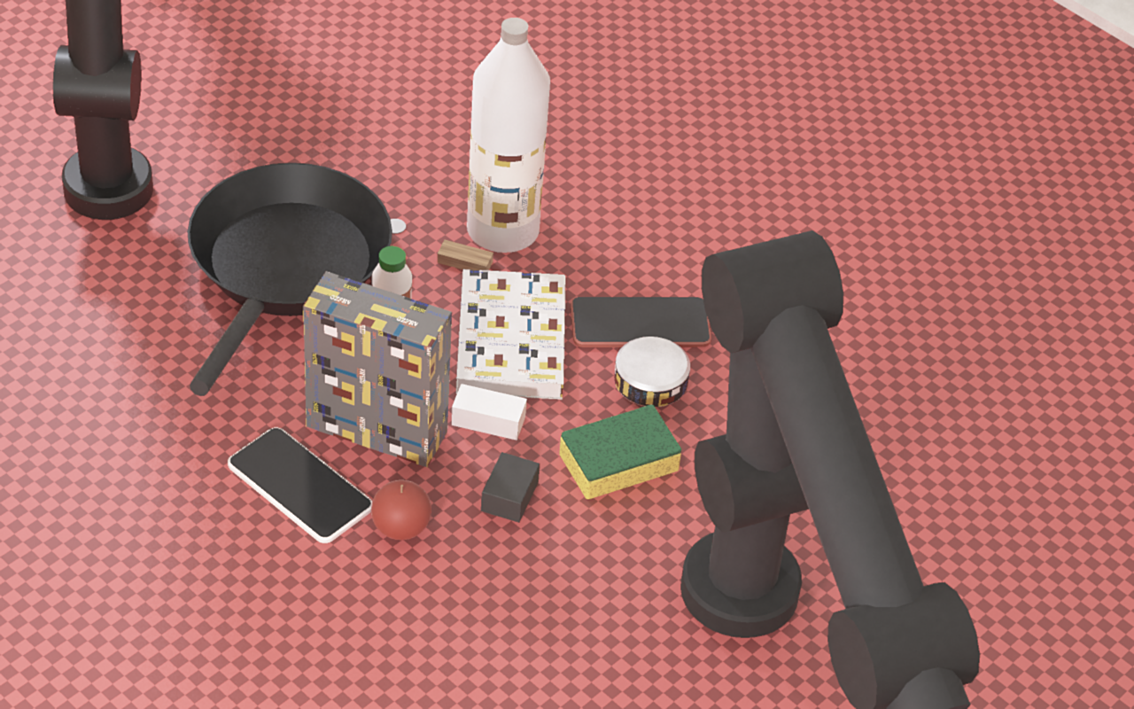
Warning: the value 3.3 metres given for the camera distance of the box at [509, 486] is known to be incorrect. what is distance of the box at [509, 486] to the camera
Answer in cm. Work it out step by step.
Actual size ≈ 5.1 cm
Endpoints: (489, 477), (531, 496)
Apparent size = √((531 − 489)² + (496 − 477)²) = 46 px
Focal length ≈ 2450 px
Distance from the camera = focal length × actual size ÷ apparent size = 2450 × 5.1 ÷ 46 = 271.6 cm
